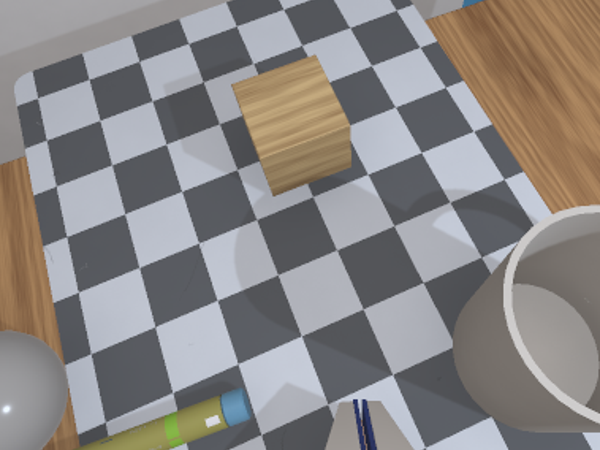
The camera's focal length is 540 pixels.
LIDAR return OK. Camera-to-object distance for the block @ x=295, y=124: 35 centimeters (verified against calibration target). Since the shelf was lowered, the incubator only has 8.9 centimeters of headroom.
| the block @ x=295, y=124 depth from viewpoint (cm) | 35 |
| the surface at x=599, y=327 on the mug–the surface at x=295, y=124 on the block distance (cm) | 22.8 |
